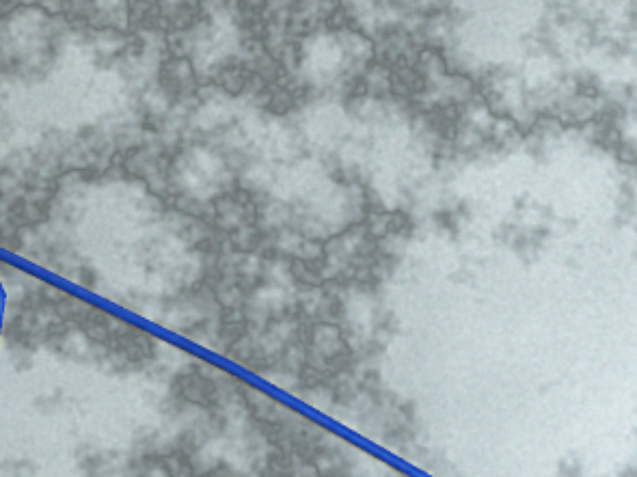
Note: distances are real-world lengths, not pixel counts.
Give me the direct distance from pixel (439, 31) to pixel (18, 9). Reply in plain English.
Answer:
Roughly 13.6 cm in a straight line.
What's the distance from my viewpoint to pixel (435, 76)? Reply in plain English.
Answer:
Estimated at 35.7 cm.
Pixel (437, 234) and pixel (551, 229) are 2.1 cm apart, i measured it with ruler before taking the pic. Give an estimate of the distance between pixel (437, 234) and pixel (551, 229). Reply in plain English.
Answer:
I'll go with the given 2.1 cm.
